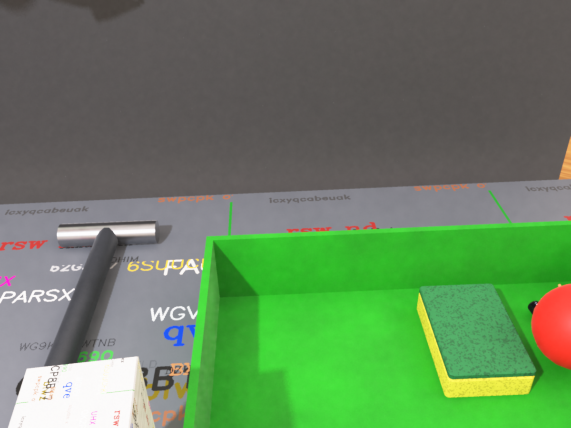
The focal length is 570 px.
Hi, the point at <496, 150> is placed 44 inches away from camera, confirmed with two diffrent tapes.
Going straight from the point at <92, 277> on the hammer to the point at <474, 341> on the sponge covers 20 inches.
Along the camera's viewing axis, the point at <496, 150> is 44 inches out.
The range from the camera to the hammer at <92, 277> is 31 inches.
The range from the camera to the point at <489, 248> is 30 inches.
